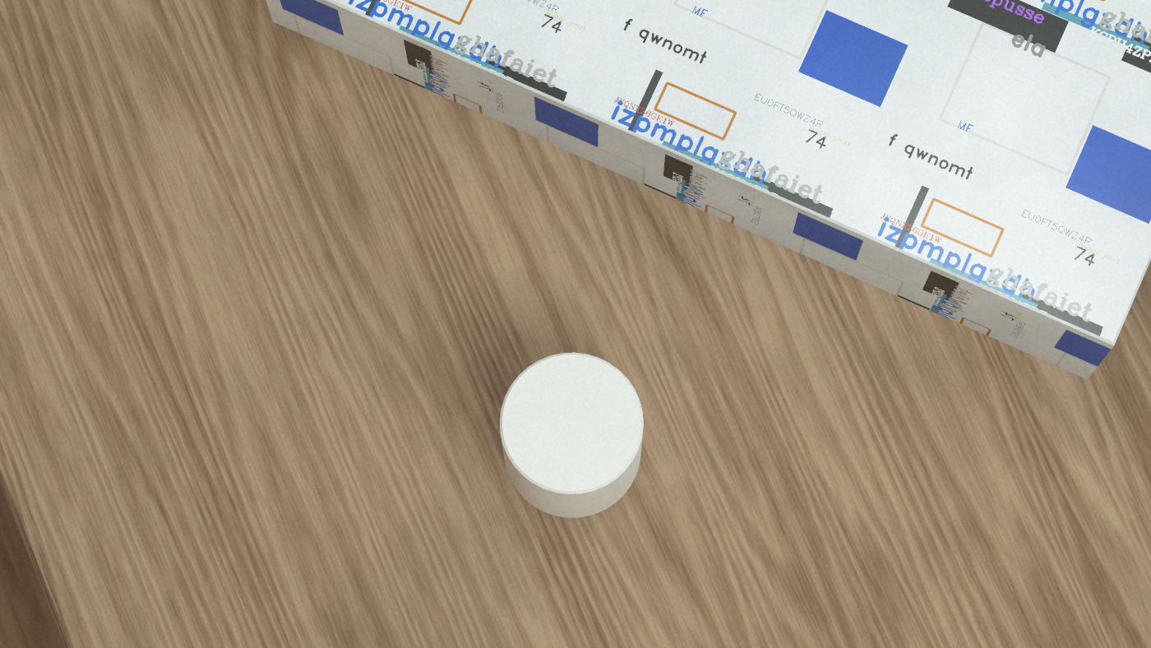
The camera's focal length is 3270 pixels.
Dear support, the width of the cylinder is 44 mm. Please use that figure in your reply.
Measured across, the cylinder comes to 44 mm.
